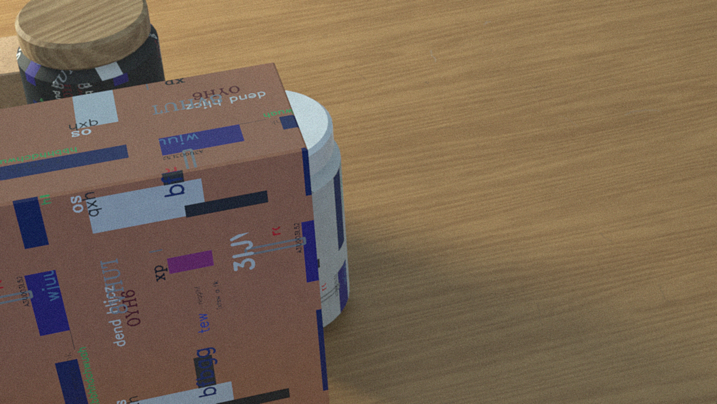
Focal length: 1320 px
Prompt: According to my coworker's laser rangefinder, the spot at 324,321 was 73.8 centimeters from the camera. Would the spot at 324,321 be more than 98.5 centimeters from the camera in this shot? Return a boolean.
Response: false

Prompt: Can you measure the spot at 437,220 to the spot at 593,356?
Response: Straight line: 14.6 centimeters.

